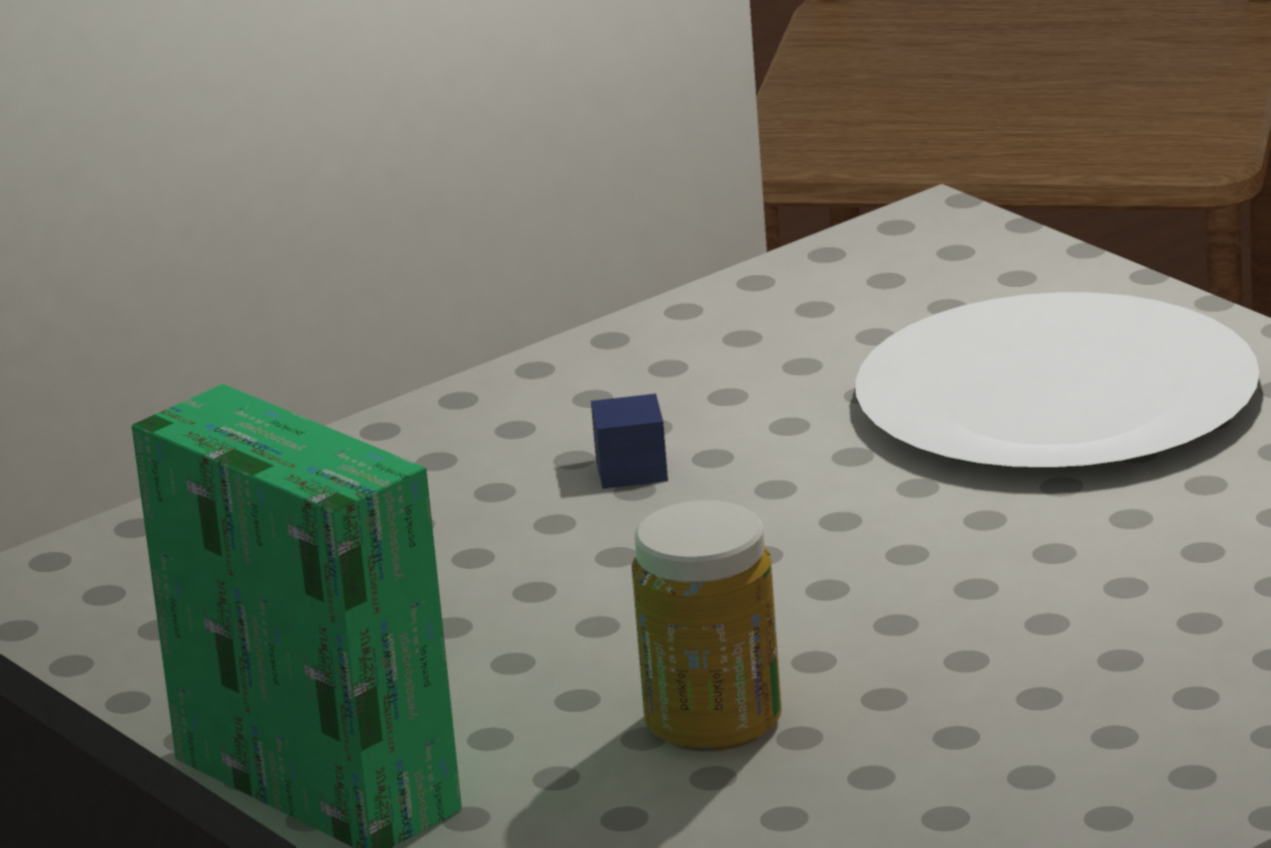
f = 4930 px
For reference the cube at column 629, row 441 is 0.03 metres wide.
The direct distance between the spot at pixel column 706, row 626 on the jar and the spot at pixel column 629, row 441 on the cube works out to 0.24 metres.
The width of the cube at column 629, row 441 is 0.03 metres.
